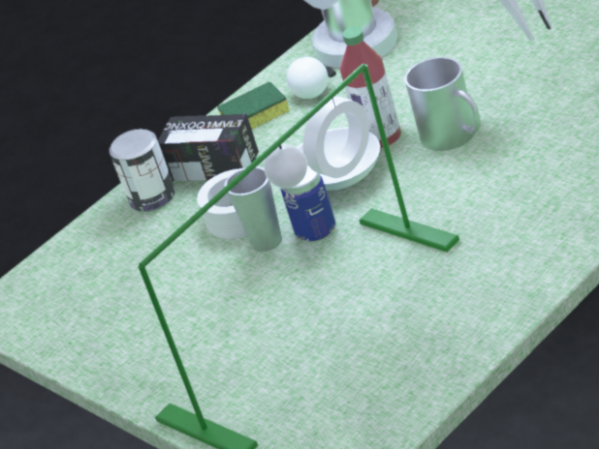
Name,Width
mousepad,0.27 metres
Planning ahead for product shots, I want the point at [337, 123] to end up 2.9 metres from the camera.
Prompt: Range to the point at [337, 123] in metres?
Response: approx. 2.86 metres

